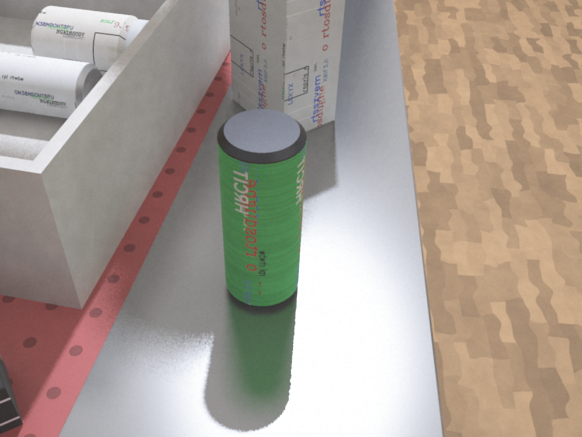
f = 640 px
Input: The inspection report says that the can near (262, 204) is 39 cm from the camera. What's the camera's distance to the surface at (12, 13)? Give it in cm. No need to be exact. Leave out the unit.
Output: 77
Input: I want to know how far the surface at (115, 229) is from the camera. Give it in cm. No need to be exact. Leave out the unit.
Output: 49
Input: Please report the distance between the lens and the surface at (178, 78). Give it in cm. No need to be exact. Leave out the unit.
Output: 58
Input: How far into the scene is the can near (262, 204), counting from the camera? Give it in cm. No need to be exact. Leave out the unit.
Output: 39
